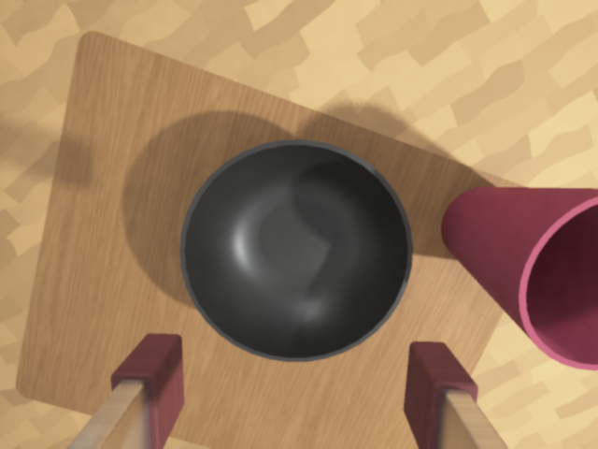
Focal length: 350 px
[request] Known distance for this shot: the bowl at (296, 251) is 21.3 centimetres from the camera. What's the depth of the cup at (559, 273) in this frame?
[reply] That's 17.7 centimetres.
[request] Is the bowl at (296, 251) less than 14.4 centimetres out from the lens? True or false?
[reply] false
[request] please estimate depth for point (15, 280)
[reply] 22 centimetres from the camera.
